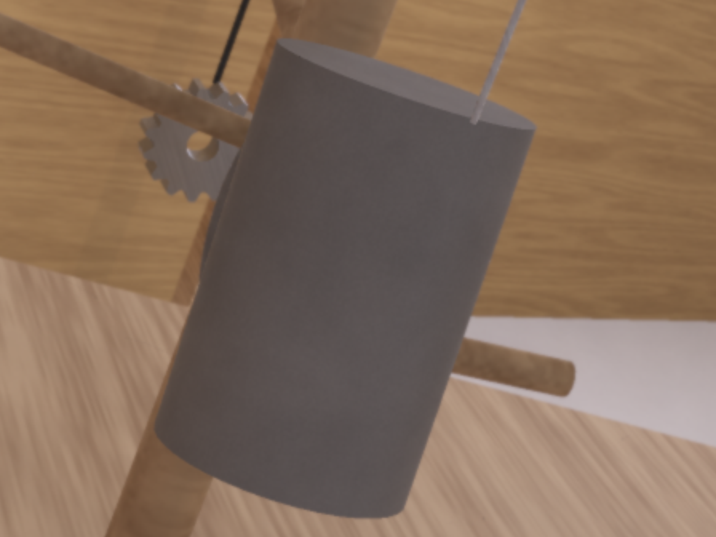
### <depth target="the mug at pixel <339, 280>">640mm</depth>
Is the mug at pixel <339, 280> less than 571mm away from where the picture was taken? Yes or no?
no

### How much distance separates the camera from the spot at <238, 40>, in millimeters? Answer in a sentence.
The range from the camera to the spot at <238, 40> is 4804mm.

